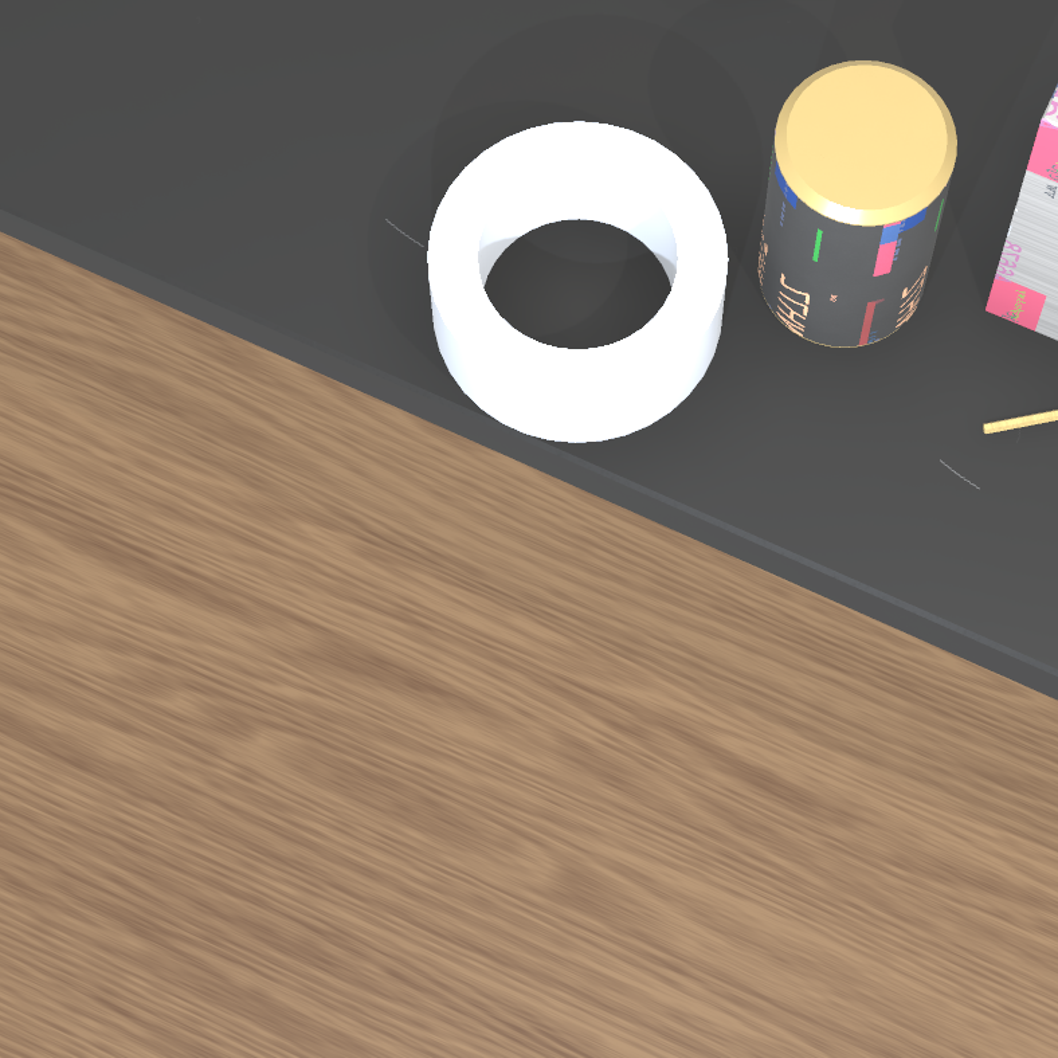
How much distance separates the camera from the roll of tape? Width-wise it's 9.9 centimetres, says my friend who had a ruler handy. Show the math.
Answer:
Real size ≈ 9.9 cm (given)
Opposite edges: (429, 291), (725, 272)
Size in the image = sqrt((725 - 429)^2 + (291 - 272)^2) = 297 px
Focal length ≈ 3330 px
Distance from the camera = focal length * real size / size in the image = 3330 * 9.9 / 297 = 111.0 cm
